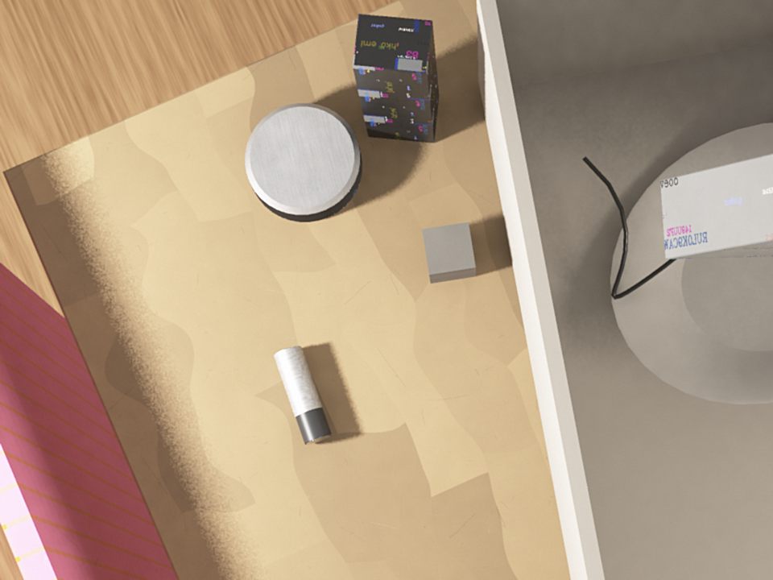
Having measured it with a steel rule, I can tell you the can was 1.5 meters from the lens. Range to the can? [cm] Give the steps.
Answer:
Depth ≈ 150.0 cm (given)
So the depth is 150.0 cm.
